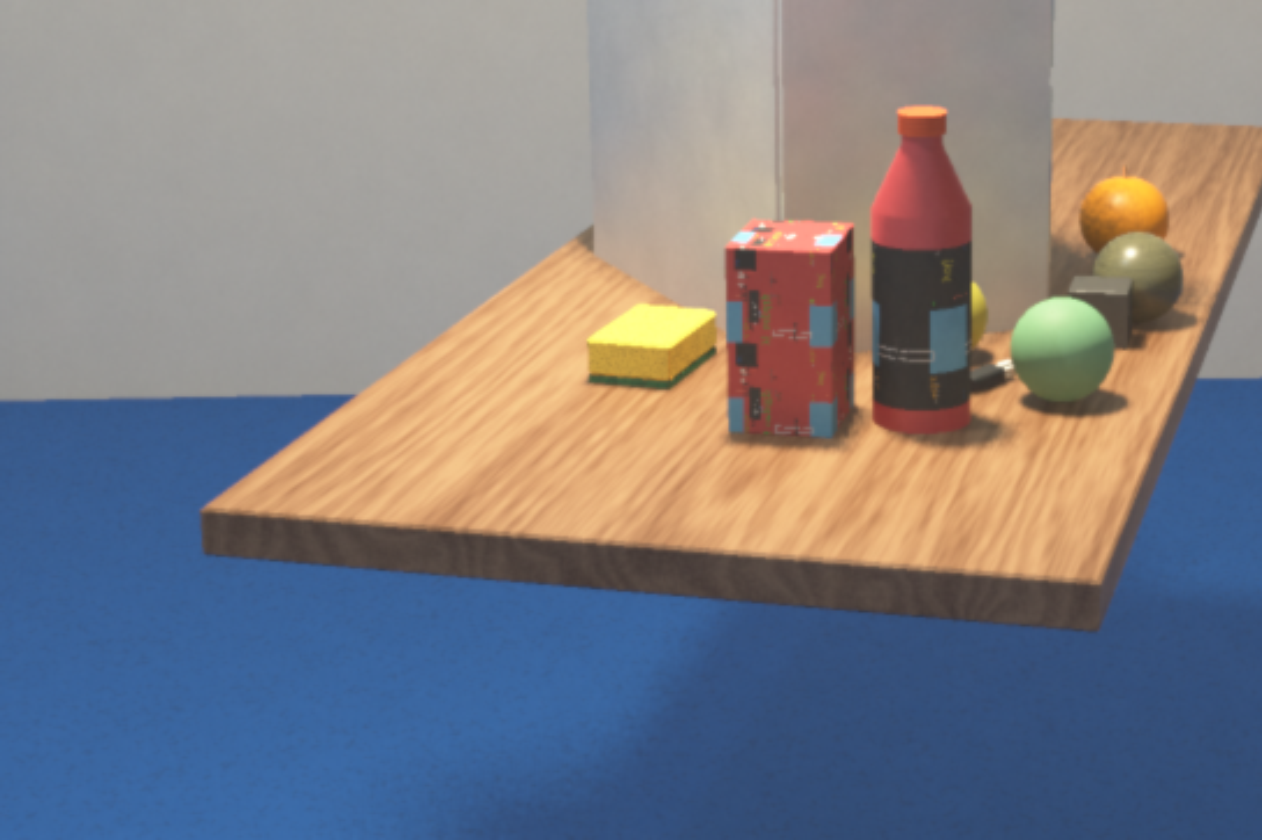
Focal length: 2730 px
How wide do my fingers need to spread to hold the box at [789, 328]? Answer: 8 centimetres
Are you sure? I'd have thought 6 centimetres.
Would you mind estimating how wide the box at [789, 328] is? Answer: 8 centimetres
